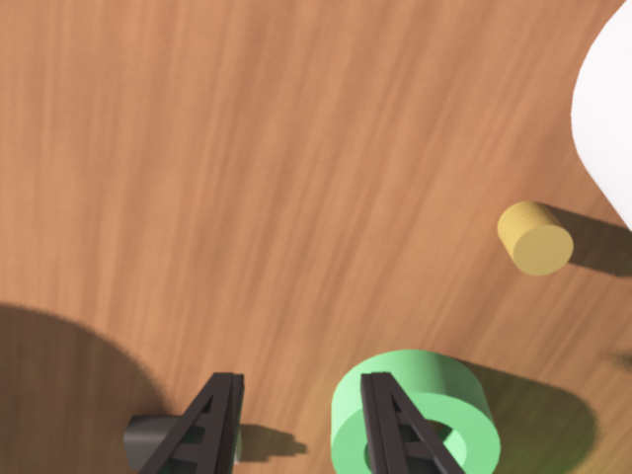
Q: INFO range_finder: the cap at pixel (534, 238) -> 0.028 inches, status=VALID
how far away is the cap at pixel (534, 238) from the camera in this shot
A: It looks closer to 5.2 inches, so I'd double-check that 0.028 inches.
